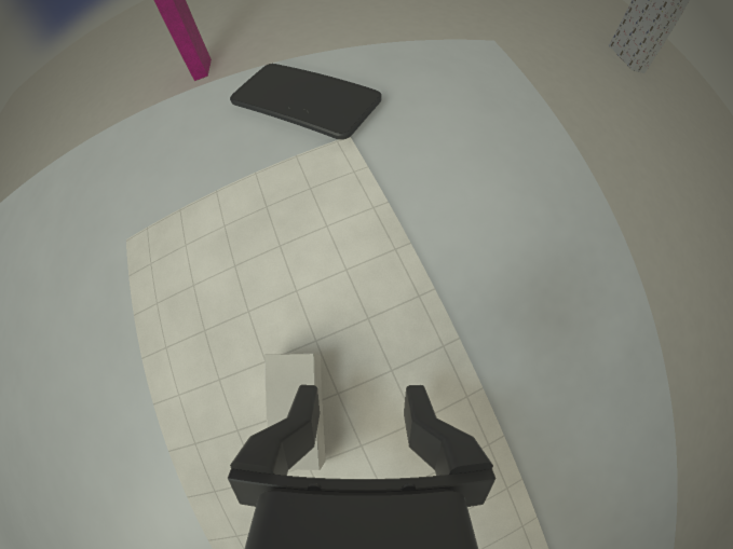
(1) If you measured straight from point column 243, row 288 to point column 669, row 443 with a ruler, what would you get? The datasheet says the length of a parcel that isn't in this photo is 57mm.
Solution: About 395mm
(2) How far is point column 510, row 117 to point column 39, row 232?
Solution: About 575mm
